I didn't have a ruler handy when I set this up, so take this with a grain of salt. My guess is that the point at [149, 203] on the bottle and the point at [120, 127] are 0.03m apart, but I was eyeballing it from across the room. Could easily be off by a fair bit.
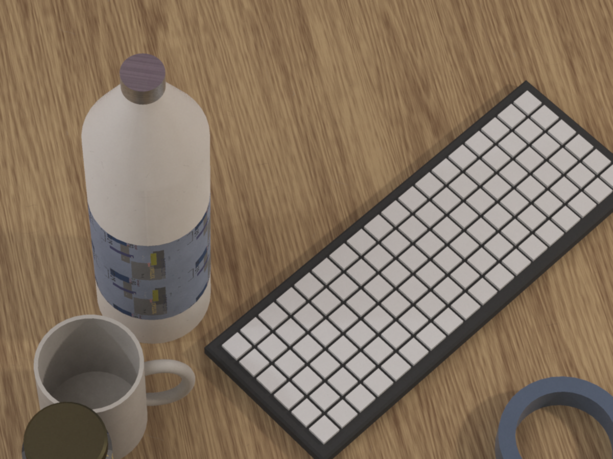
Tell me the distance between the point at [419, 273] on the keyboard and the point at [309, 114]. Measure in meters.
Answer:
0.18m.
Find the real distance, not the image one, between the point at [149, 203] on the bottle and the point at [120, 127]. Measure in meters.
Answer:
0.06m.
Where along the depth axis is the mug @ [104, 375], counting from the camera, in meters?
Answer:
1.71m.
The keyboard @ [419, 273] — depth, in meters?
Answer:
1.74m.
